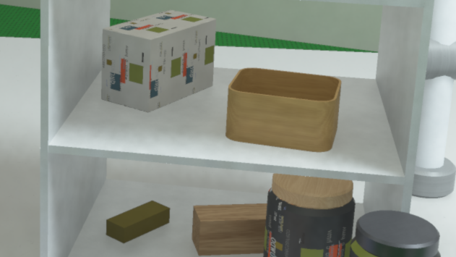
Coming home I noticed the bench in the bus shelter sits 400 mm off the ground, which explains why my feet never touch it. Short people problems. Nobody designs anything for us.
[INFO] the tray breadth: 100 mm
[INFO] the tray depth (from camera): 834 mm
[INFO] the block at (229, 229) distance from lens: 959 mm
